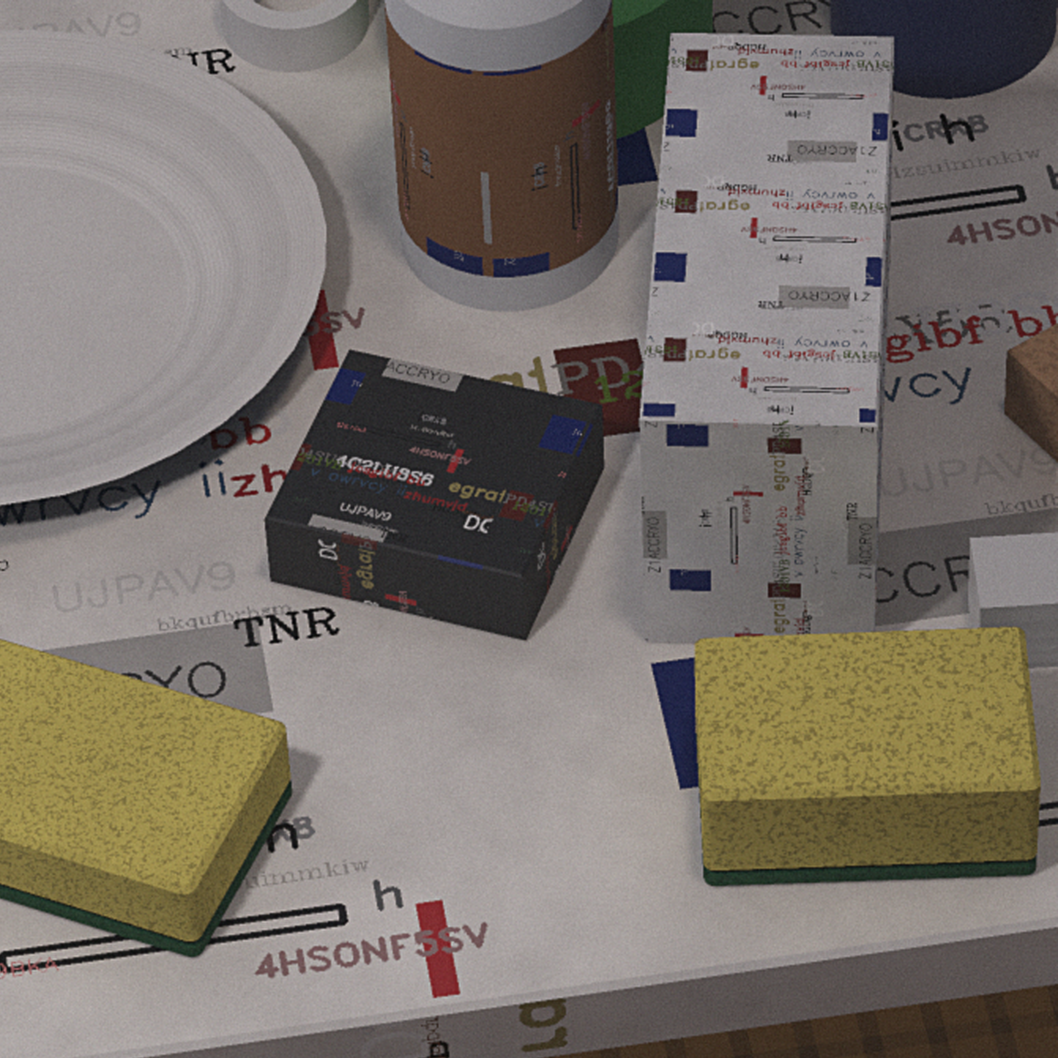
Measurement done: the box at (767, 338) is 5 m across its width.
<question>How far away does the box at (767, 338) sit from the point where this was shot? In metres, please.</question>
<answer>It's about 1.63 m away.</answer>
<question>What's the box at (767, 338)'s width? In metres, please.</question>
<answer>That 5 m doesn't fit this picture. I'd estimate 0.07 m.</answer>
